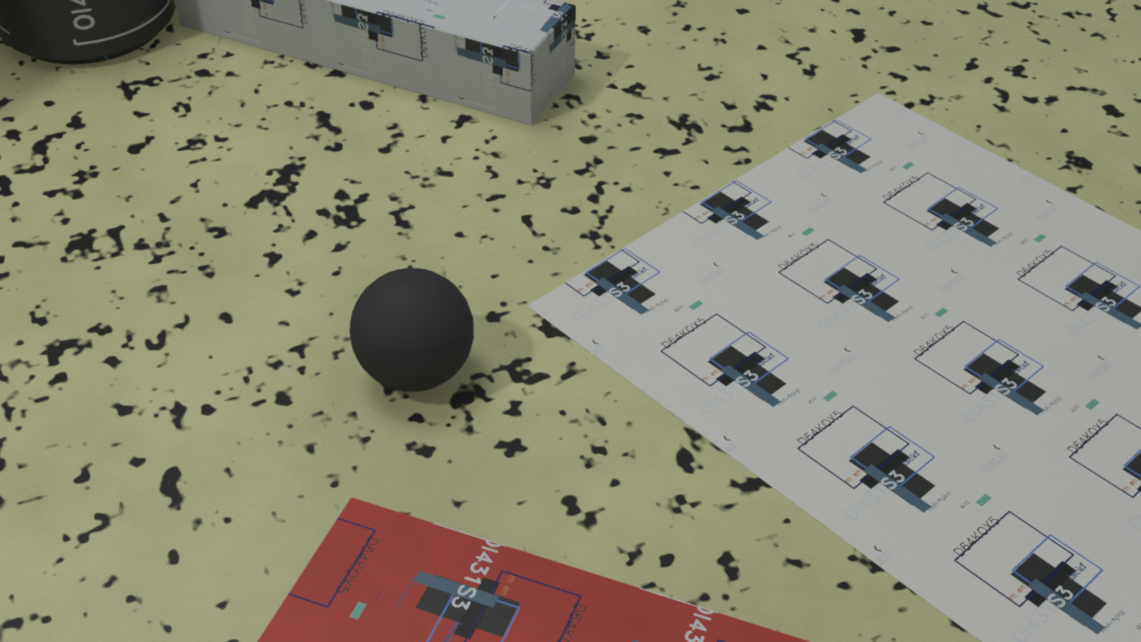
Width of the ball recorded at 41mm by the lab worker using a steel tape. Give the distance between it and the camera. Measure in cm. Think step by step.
Actual span ≈ 4.1 cm (your figure)
Edges: (368, 373), (455, 286)
Span in pixels = √((455 − 368)² + (373 − 286)²) = 123 px
Focal length ≈ 1480 px
Distance from the camera = focal length × actual span ÷ span in pixels = 1480 × 4.1 ÷ 123 = 49.3 cm
